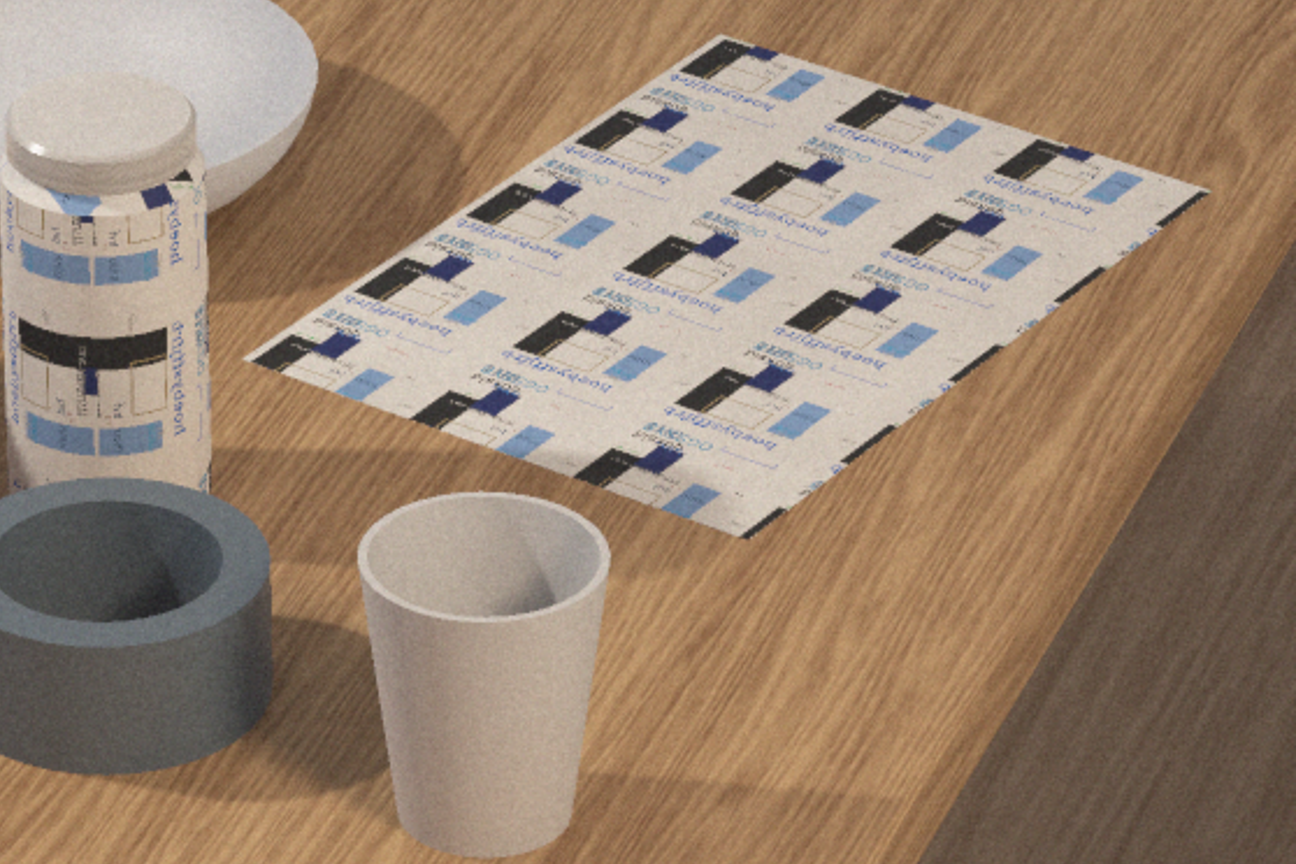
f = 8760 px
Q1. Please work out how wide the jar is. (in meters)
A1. Approximately 0.07 m.

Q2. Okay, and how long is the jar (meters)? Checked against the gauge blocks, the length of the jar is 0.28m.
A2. 0.28 m.

